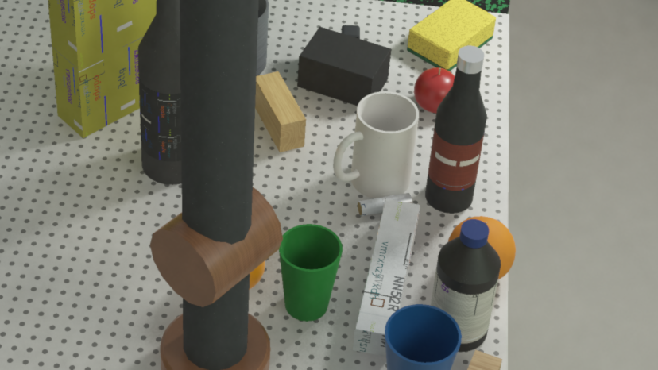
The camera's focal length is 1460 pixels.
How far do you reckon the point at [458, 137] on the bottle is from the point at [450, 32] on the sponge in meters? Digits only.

0.32

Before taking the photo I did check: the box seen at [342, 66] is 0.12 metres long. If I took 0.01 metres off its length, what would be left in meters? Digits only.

0.11

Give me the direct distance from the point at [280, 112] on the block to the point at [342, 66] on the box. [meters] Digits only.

0.12

